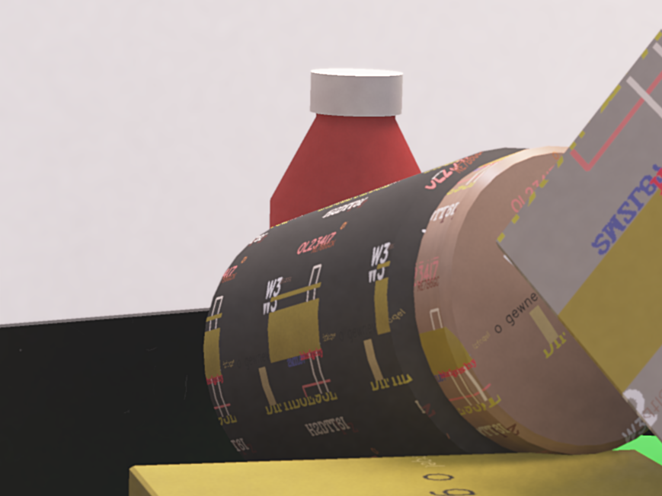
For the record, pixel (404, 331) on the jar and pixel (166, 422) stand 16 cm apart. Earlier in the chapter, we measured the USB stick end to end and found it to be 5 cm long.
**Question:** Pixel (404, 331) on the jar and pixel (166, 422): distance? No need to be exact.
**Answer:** 16 cm

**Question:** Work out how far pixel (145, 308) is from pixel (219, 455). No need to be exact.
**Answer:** 438 cm

